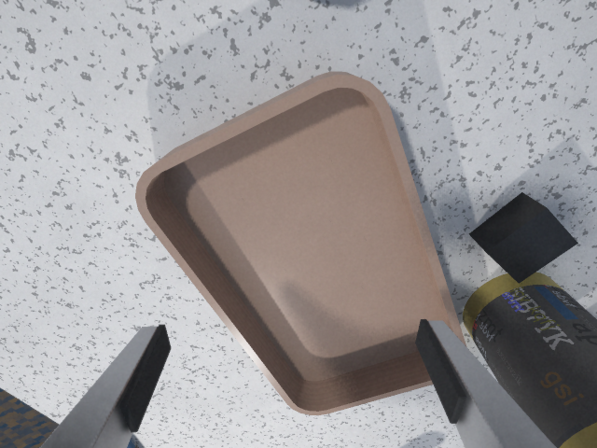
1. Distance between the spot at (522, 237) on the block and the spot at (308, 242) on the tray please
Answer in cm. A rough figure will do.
about 12cm
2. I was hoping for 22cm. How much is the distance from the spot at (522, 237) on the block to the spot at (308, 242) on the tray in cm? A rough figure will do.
about 12cm
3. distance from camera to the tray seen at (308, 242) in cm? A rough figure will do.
about 21cm
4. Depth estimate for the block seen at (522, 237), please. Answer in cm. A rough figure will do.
about 18cm
